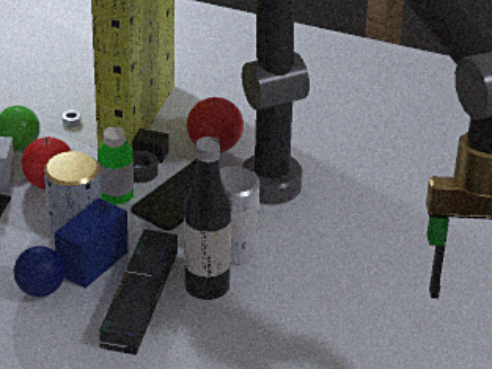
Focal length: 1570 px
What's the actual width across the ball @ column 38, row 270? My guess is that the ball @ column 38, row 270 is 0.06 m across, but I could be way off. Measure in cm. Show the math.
Depth ~ 202.2 cm
Opposite edges: (14, 271), (63, 271)
Apparent size = 63 - 14 = 49 px
Physical size = depth * apparent size / focal length = 202.2 * 49 / 1570 = 6.3 cm
